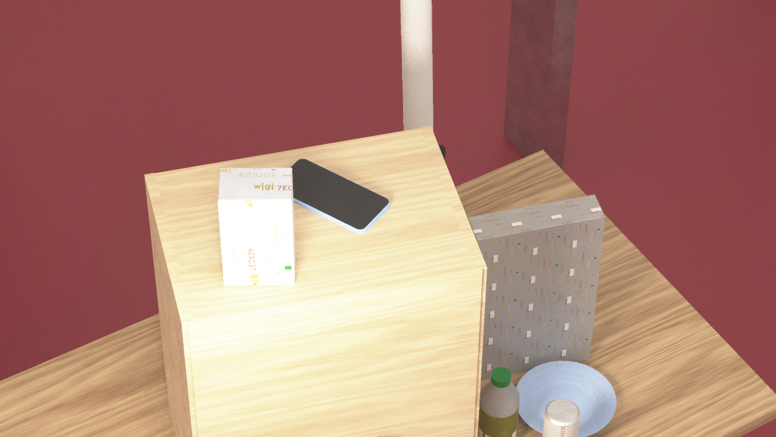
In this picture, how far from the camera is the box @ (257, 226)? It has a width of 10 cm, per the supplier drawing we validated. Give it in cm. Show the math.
Physical span = 10.0 cm (given)
Edge pixels: (219, 227), (293, 225)
Apparent span = √((293 − 219)² + (227 − 225)²) = 74 px
Focal length ≈ 2100 px
Distance from the camera = focal length × physical span / apparent span = 2100 × 10.0 / 74 = 283.8 cm
